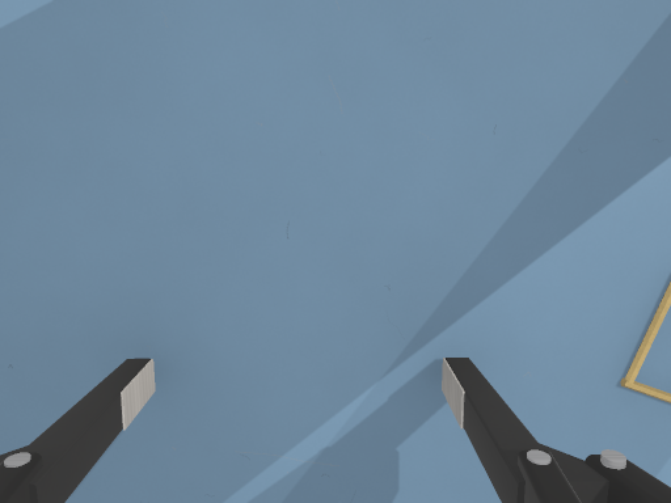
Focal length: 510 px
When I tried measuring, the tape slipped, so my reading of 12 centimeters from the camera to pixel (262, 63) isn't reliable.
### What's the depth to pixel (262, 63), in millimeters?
151 millimetres

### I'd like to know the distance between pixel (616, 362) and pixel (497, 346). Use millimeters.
39 millimetres

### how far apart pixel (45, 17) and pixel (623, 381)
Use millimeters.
211 millimetres

